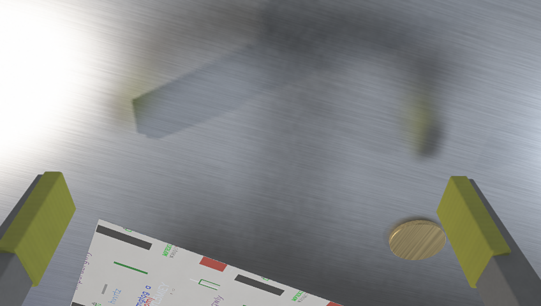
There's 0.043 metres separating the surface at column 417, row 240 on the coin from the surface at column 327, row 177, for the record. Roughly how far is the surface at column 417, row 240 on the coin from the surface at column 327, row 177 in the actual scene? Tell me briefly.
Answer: Based on your figure, 0.043 metres.
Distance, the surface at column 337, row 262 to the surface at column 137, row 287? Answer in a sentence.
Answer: I get 0.088 metres.
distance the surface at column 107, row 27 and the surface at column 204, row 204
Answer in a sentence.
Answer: I get 0.067 metres.
